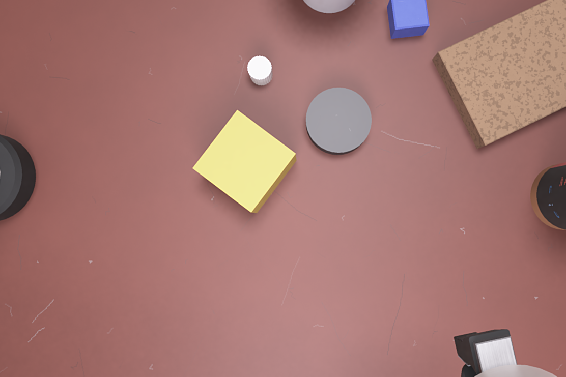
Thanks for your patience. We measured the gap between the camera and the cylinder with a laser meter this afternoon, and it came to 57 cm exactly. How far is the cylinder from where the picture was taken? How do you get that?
Distance ≈ 57.0 cm, as given
So the depth is 57.0 cm.
